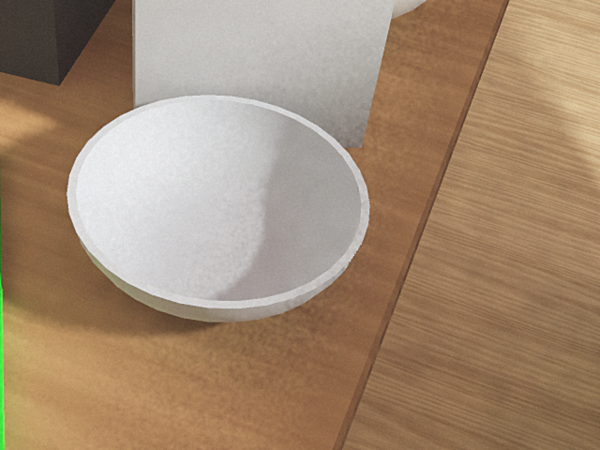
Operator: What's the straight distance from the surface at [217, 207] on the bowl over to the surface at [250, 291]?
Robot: Estimated: 4.3 cm.
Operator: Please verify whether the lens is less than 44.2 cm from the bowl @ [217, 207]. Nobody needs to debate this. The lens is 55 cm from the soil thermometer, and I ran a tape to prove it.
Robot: yes
